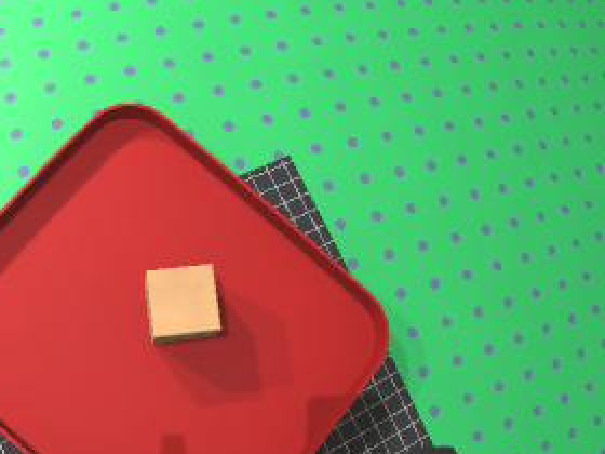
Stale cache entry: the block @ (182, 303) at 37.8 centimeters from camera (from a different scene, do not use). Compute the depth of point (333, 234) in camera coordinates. Roughly 39.8 centimeters
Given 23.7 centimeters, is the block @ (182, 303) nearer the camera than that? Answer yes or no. No
